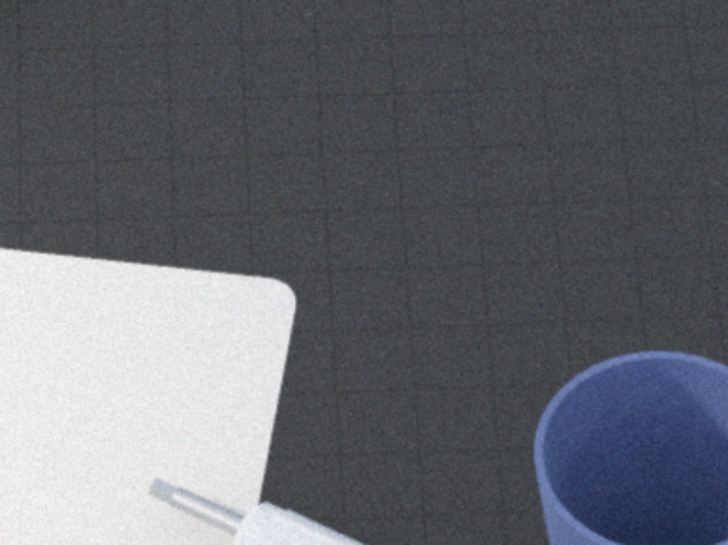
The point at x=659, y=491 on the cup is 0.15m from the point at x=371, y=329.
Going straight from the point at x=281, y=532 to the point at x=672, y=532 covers 0.15m.
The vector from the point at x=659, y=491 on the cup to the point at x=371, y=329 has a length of 0.15m.
